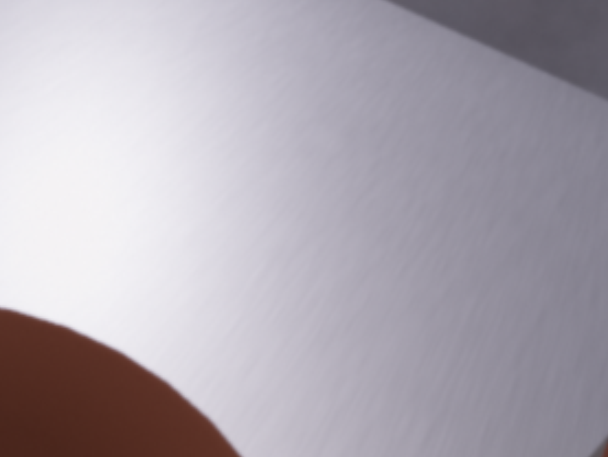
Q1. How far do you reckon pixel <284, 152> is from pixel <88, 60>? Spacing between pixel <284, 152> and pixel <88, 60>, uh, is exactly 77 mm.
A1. 77 mm.

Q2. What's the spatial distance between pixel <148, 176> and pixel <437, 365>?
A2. 101 mm.

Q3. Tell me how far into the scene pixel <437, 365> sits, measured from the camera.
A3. 251 mm.

